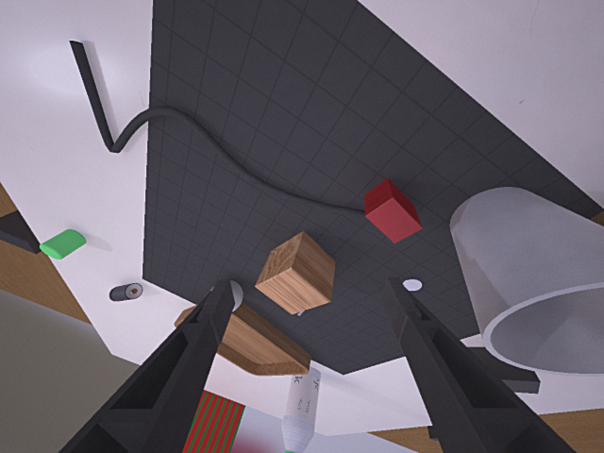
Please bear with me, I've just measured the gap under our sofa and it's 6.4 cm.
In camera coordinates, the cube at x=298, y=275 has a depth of 16.9 cm.
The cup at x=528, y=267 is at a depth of 9.2 cm.
